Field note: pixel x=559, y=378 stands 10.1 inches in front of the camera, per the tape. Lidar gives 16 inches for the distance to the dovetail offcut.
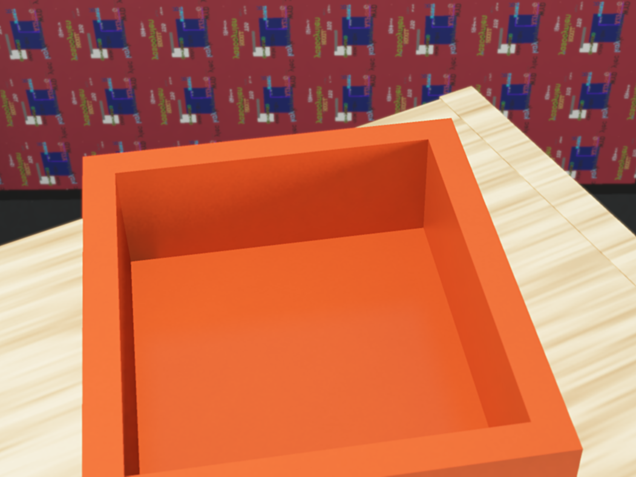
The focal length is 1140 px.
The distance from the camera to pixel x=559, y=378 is 10.1 inches.
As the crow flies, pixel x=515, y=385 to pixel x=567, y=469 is 0.7 inches.
